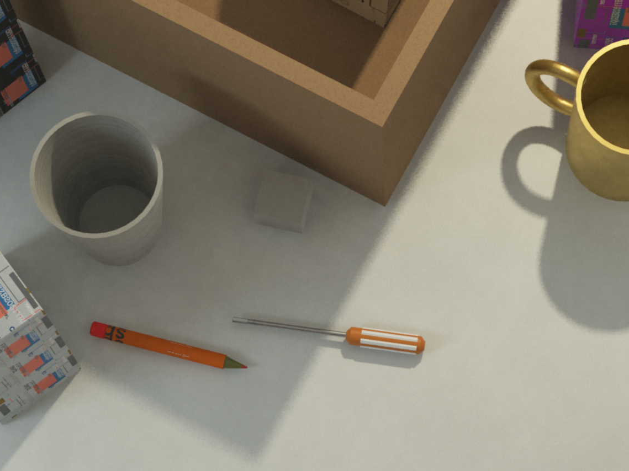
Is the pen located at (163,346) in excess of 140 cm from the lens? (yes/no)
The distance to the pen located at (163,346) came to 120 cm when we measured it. no
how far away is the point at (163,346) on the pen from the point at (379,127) roughly 19 cm
